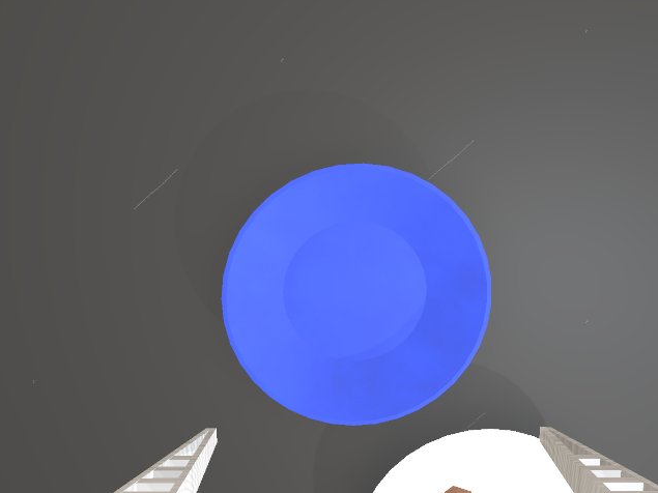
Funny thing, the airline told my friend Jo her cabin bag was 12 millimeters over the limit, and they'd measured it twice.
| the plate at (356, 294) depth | 320 millimeters. |
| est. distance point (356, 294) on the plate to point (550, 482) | 203 millimeters. |
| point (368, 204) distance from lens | 304 millimeters. |
